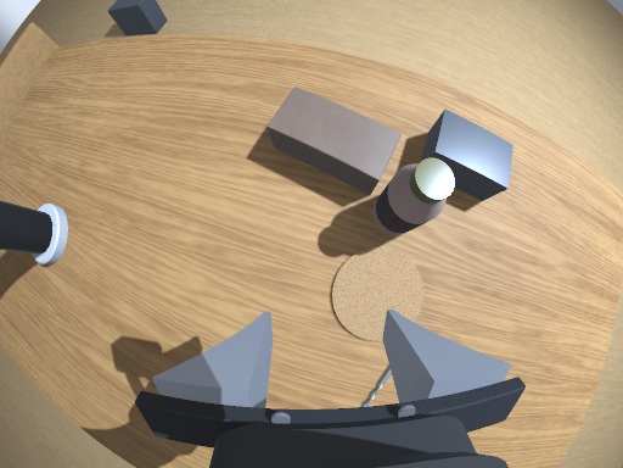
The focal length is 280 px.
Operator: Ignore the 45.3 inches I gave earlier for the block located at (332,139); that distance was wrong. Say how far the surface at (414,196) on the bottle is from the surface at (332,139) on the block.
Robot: 3.8 inches
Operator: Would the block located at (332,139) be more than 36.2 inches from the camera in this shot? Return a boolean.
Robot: false
